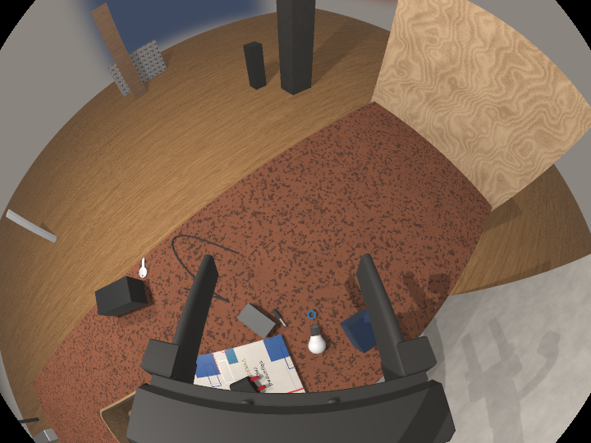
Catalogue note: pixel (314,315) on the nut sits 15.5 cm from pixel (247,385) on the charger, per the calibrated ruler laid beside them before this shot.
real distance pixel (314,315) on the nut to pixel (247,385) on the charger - 15.5 cm
